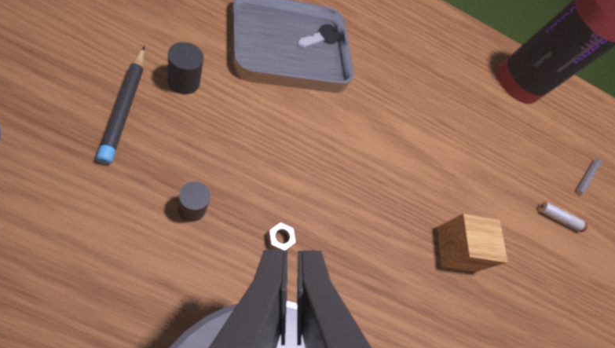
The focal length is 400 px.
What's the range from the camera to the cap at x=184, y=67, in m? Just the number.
0.27
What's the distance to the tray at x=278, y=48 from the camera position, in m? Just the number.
0.341
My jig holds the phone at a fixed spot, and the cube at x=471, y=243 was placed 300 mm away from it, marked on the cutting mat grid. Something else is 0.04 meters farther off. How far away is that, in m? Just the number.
0.34
